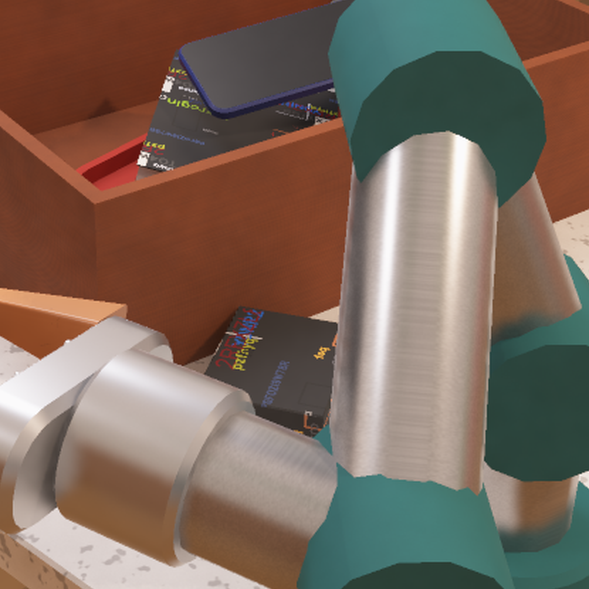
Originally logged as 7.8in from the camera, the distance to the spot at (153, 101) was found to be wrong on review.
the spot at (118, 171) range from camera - 39.3in
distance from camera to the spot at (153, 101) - 43.2in
